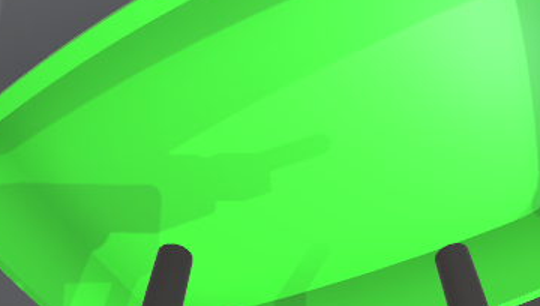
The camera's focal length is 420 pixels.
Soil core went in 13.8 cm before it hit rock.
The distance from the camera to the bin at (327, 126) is 19.4 cm.
